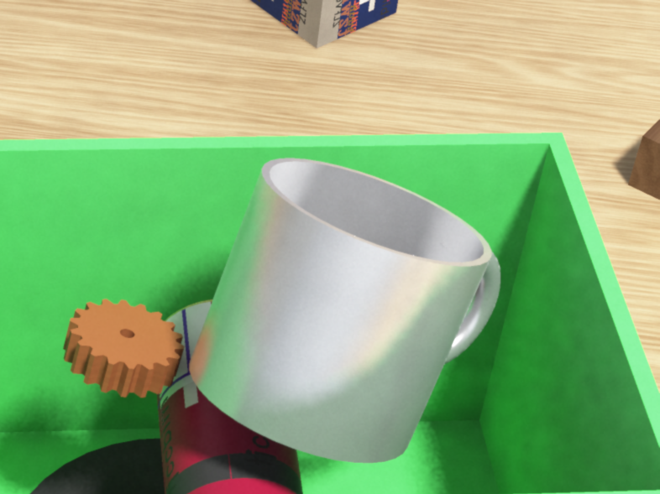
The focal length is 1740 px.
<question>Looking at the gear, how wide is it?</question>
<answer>0.045 m.</answer>
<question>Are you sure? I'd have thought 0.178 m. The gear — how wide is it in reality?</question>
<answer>0.045 m.</answer>
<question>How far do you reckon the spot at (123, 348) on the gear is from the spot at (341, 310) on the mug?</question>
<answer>0.107 m.</answer>
